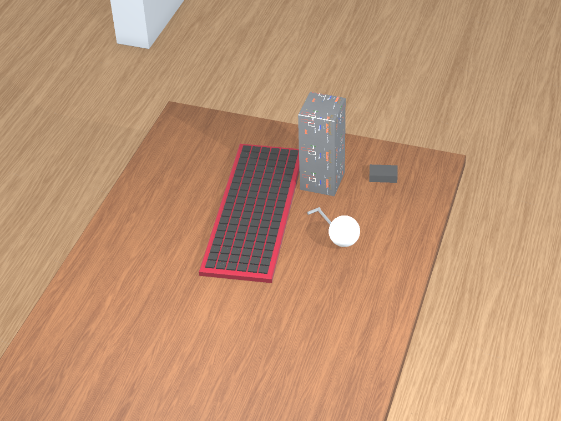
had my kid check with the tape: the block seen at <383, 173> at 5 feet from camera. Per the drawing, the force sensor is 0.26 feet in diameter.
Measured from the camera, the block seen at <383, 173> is 5 feet away.
